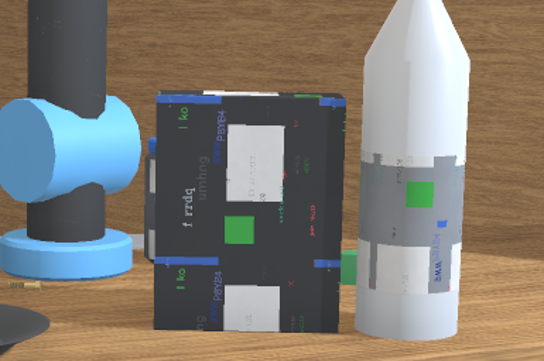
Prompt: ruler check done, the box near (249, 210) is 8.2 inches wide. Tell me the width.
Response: 8.2 inches

